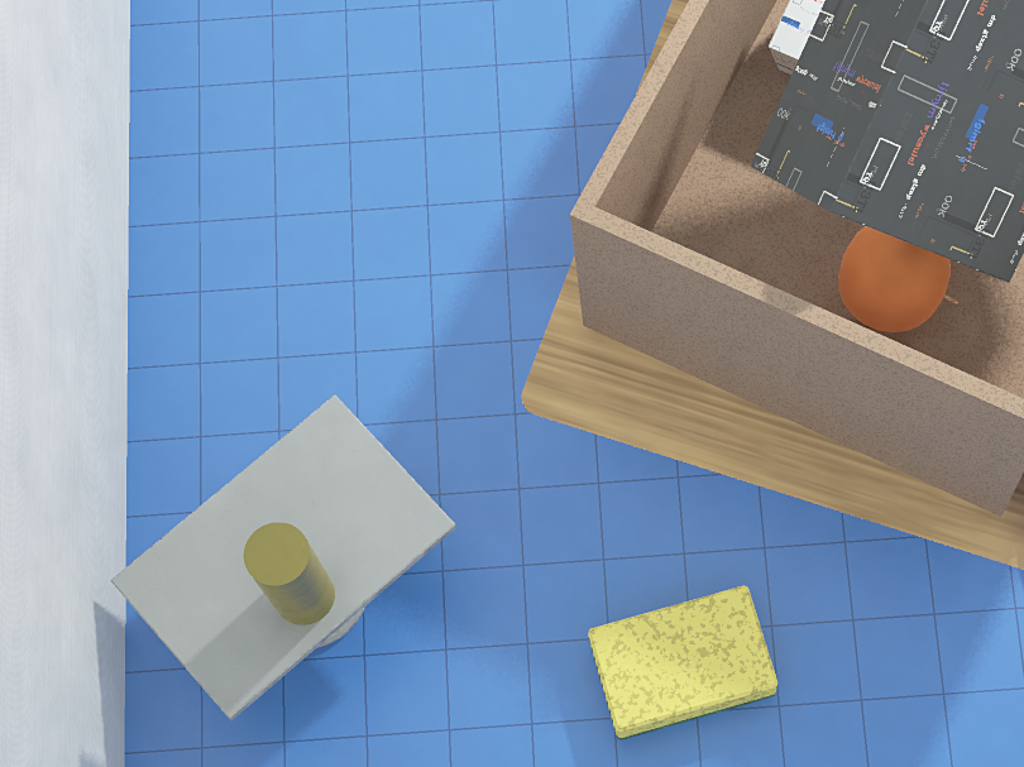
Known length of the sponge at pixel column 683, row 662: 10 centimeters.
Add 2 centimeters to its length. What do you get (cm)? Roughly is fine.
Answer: 12
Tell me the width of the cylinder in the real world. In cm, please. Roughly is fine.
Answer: 3
